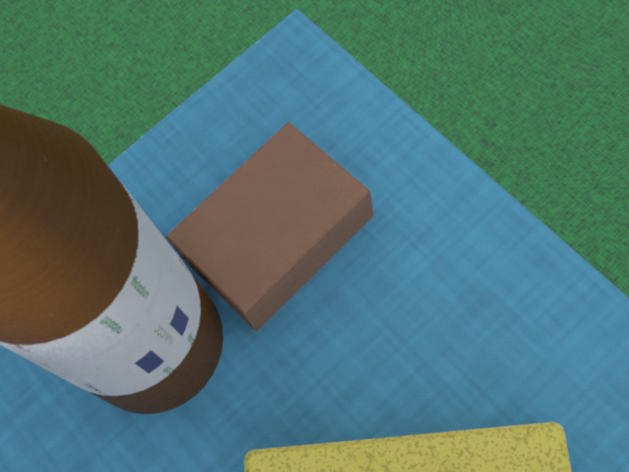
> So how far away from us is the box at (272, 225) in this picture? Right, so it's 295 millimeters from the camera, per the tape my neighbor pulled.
Along the camera's viewing axis, the box at (272, 225) is 295 millimeters out.
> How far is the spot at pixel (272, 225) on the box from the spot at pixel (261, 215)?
A straight line from the spot at pixel (272, 225) on the box to the spot at pixel (261, 215) would be 6 millimeters long.
